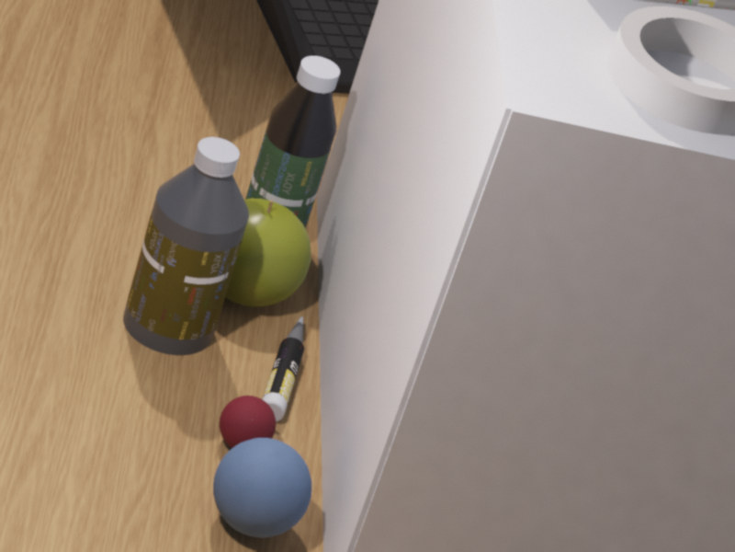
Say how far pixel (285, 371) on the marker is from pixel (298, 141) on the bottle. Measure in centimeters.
Approx. 19 centimetres.
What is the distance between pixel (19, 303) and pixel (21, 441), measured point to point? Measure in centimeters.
Approx. 15 centimetres.
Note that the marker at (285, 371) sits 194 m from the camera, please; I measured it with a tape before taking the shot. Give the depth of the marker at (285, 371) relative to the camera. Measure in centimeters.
I think there's been a mix-up: it looks like 194 centimetres, not 194 m.
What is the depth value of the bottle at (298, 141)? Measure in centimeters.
Approx. 201 centimetres.
